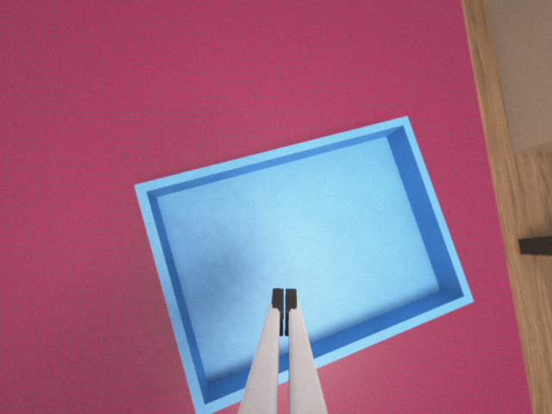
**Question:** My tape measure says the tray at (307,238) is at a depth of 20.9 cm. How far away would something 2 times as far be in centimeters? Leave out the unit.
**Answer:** 41.8

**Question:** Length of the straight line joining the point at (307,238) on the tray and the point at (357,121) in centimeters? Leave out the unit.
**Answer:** 11.1

